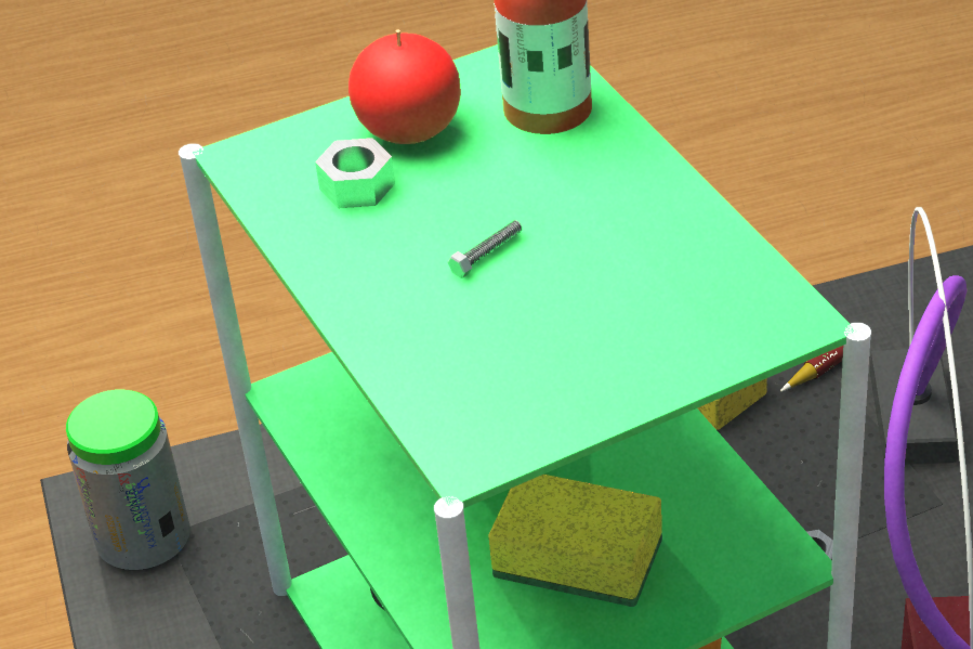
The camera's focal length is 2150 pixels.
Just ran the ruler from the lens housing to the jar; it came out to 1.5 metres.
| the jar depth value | 1.5 metres |
